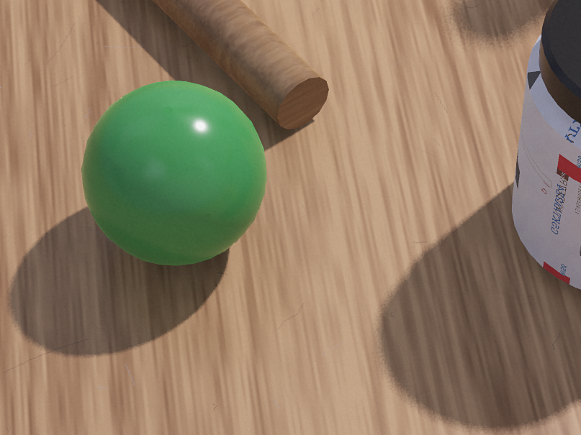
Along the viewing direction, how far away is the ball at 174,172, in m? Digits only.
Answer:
0.636
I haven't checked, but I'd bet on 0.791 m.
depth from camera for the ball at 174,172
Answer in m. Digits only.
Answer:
0.636
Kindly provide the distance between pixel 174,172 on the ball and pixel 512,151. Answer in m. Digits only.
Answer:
0.15
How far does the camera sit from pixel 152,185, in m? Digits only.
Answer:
0.637
